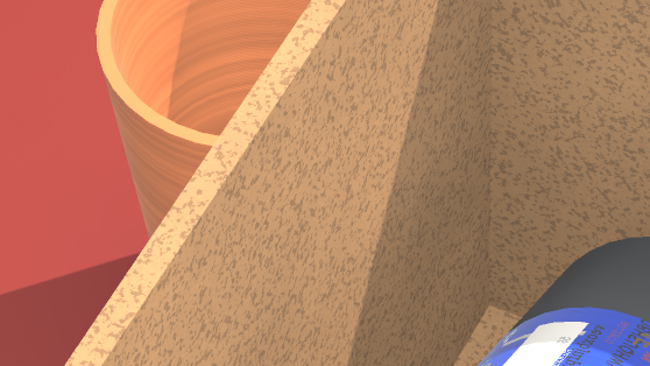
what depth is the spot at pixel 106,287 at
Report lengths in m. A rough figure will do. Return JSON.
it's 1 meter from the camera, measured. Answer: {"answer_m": 1}
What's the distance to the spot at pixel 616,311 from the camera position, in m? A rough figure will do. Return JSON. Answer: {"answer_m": 0.88}
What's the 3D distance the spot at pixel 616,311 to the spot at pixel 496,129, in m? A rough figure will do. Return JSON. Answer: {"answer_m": 0.07}
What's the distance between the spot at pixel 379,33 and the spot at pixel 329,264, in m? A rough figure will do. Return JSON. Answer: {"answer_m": 0.06}
